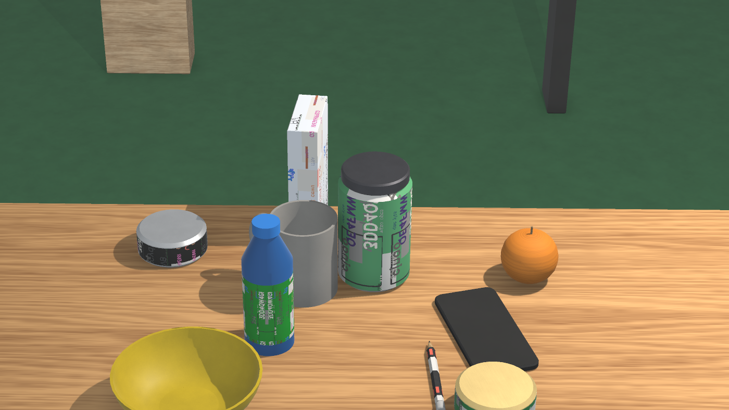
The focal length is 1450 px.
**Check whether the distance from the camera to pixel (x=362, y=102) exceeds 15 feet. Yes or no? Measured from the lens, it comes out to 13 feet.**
no

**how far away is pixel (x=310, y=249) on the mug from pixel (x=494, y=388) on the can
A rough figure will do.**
roughly 1 foot

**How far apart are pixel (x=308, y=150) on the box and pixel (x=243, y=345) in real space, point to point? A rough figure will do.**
roughly 1 foot

